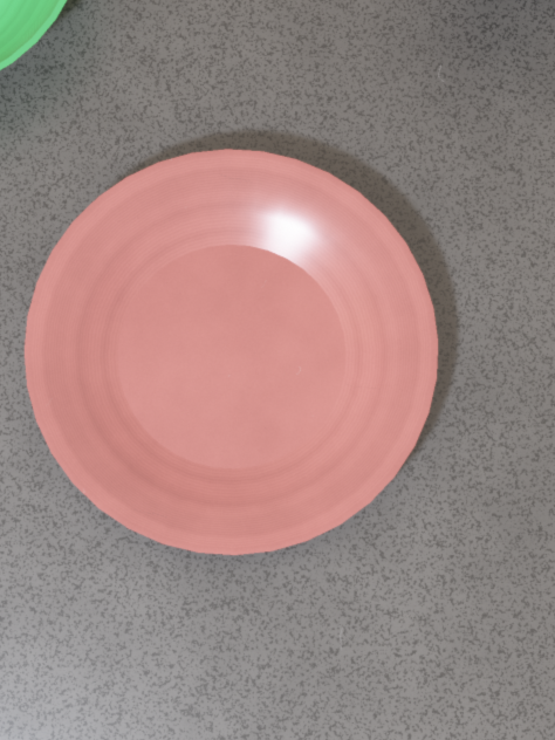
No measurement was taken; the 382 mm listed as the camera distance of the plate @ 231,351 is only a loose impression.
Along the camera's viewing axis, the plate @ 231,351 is 677 mm out.
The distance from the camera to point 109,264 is 675 mm.
